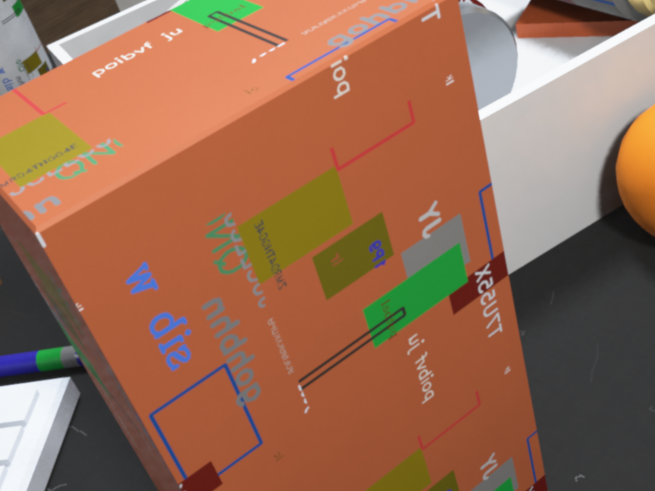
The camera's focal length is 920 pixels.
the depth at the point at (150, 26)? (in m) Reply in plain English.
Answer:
The camera sees the point at (150, 26) at a depth of 0.215m.
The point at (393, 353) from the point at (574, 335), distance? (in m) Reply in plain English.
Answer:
From the point at (393, 353) to the point at (574, 335) it is 0.142m.
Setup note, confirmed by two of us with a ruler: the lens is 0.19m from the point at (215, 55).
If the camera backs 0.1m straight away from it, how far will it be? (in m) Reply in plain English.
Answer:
That comes to 0.29m.
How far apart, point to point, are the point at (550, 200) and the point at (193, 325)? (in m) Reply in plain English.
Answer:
Measured point to point, the point at (550, 200) and the point at (193, 325) are 0.219m apart.
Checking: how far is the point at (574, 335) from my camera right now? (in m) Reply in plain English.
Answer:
In camera coordinates, the point at (574, 335) has a depth of 0.336m.
